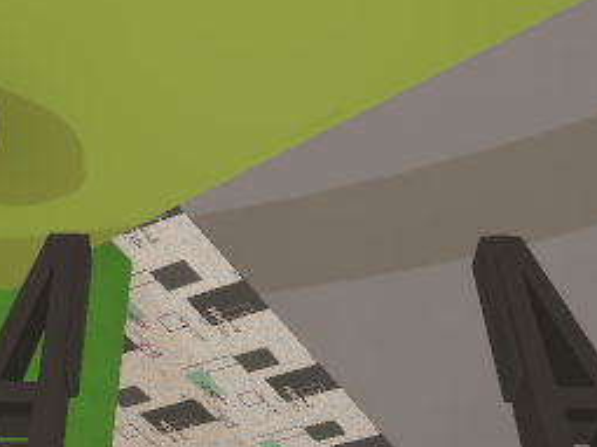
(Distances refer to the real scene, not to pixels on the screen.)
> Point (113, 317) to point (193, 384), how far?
494 millimeters
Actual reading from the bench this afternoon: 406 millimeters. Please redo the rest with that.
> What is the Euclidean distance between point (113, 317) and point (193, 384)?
406 millimeters
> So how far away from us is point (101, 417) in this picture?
1337 millimeters
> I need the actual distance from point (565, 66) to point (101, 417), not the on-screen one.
1139 millimeters
